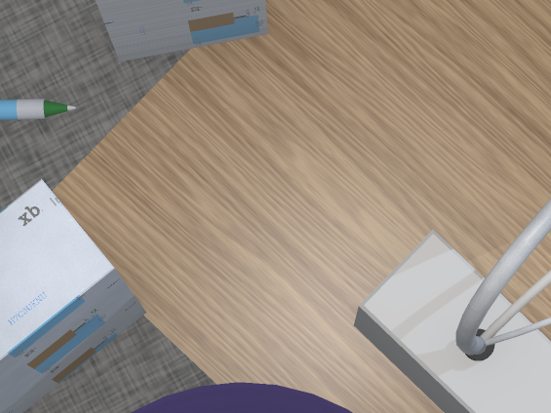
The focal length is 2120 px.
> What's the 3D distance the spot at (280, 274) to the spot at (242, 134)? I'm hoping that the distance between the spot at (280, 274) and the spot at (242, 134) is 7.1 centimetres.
My estimate is 8.9 centimetres.
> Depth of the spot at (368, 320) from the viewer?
The depth is 118.7 centimetres.
